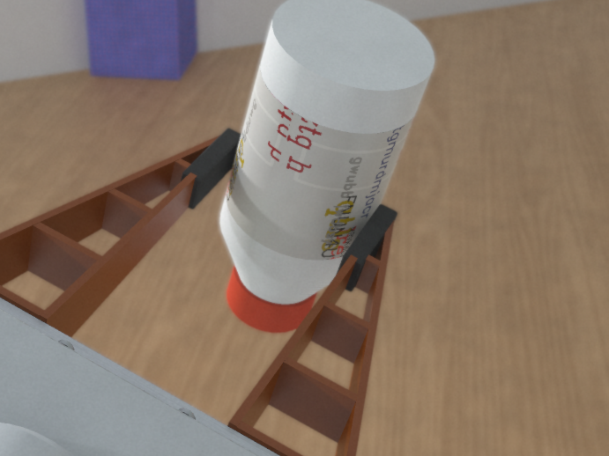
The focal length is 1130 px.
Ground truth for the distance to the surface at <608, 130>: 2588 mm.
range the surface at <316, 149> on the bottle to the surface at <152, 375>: 1442 mm
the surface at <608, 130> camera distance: 2588 mm
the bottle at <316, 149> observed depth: 317 mm
